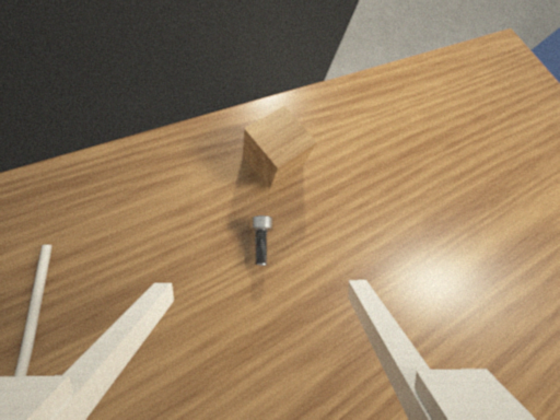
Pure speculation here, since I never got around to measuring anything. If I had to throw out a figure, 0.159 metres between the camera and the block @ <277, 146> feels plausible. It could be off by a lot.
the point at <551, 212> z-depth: 0.316 metres.
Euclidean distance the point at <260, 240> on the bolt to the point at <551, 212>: 0.378 metres.
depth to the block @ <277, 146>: 0.217 metres.
